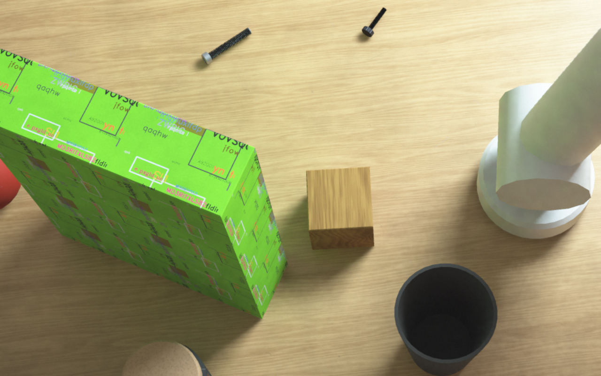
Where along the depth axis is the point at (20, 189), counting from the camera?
It's 1.209 m away.
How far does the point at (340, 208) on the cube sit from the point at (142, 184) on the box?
Somewhere around 0.272 m.
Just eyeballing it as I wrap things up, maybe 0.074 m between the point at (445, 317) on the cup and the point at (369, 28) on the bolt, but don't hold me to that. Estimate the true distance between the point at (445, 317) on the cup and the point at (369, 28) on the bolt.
I'd say 0.296 m.
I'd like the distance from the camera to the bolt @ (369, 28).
1.229 m.
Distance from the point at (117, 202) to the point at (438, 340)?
It comes to 0.332 m.
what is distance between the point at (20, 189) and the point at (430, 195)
Looks like 0.393 m.
